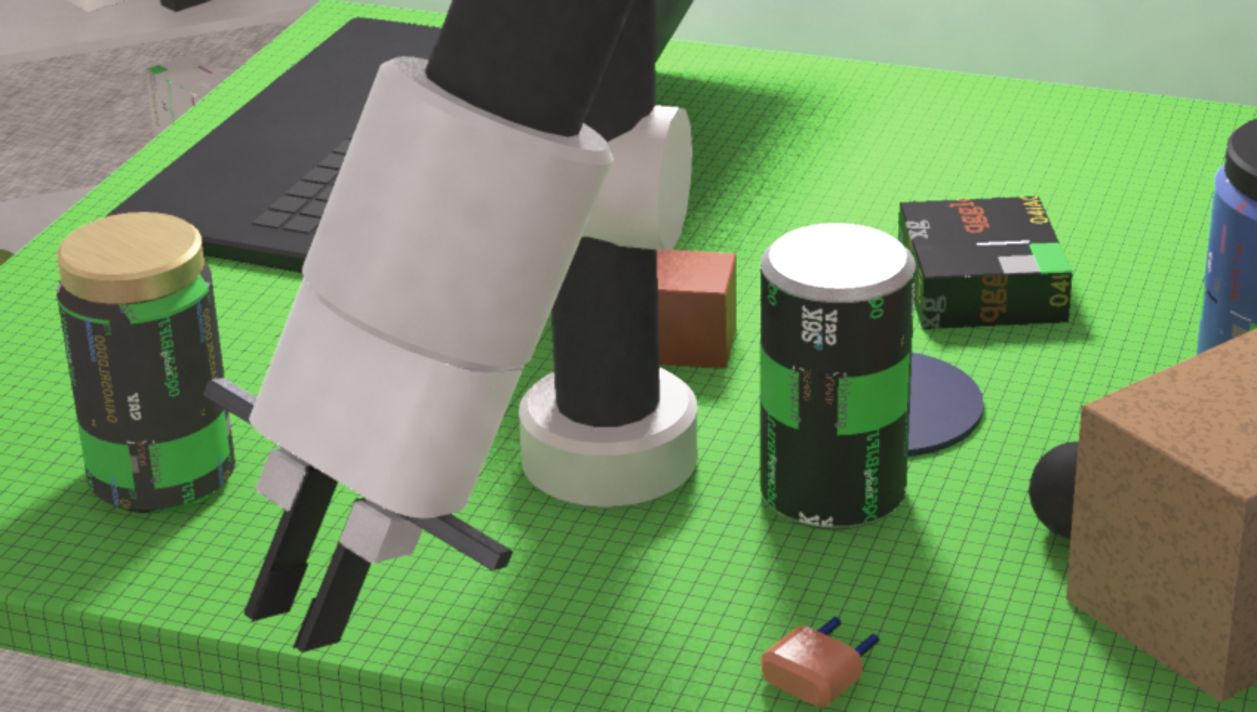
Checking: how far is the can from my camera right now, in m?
roughly 1.023 m

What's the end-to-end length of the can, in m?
roughly 0.133 m

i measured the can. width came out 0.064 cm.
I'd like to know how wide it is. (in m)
It looks closer to 0.064 m, so I'd double-check that 0.064 cm.

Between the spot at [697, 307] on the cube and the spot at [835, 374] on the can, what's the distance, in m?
roughly 0.165 m

